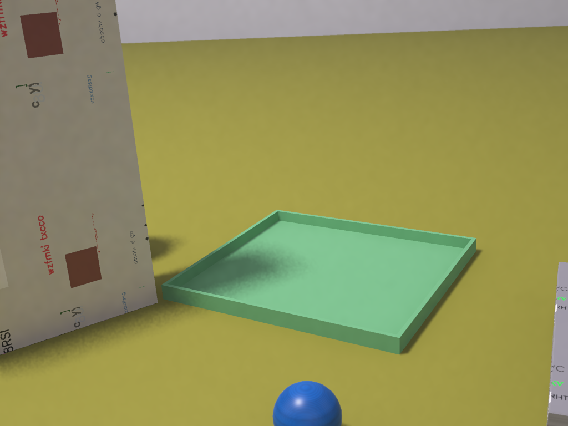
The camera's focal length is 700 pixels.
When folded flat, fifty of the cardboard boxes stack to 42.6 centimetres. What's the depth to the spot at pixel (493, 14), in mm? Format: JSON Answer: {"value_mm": 2186}
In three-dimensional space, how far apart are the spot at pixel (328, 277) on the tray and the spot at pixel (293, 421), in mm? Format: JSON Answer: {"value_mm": 234}
